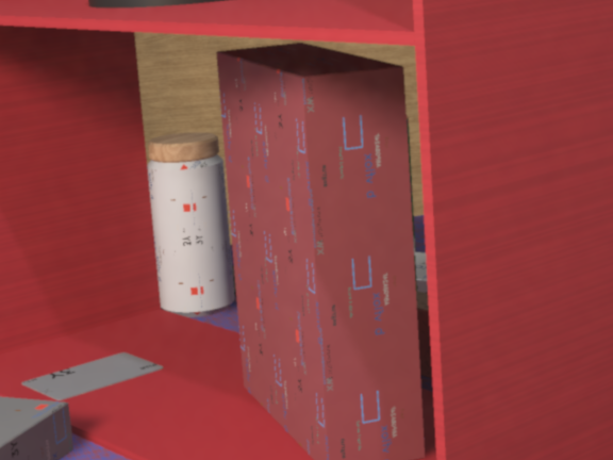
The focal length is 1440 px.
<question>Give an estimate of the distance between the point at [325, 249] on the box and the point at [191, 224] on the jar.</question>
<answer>0.37 m</answer>
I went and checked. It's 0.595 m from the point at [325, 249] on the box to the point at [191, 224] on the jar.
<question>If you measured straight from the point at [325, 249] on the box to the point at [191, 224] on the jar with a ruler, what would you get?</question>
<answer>0.595 m</answer>
